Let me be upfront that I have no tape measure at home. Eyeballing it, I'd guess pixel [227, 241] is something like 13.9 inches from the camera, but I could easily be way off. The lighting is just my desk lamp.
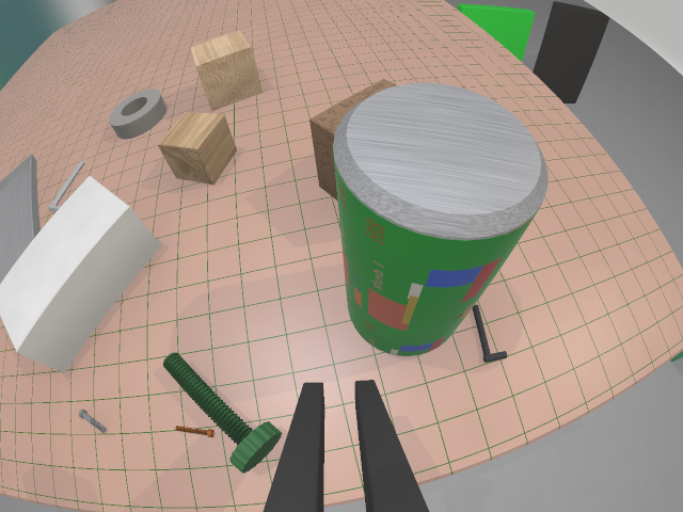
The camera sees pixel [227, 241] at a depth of 8.9 inches.
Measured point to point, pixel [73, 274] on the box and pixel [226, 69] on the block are 8.7 inches apart.
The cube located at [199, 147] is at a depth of 8.7 inches.
